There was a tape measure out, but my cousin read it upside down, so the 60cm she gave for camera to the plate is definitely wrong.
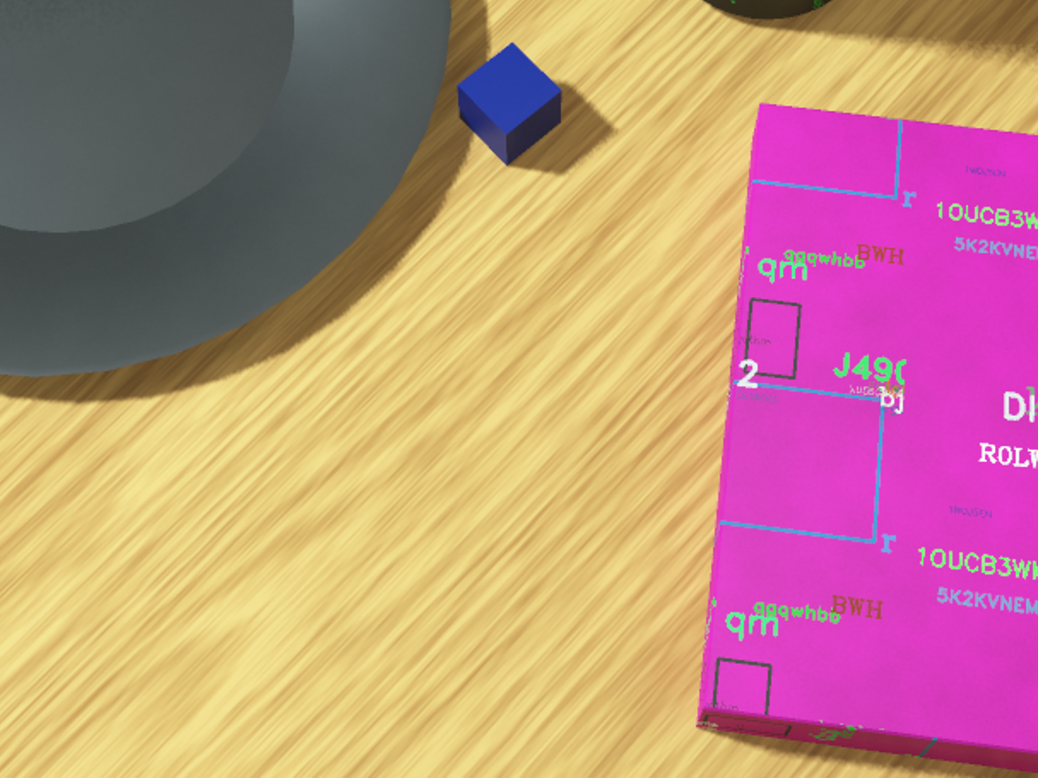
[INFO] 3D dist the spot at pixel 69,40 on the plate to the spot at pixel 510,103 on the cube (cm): 16.4
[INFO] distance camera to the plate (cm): 79.2
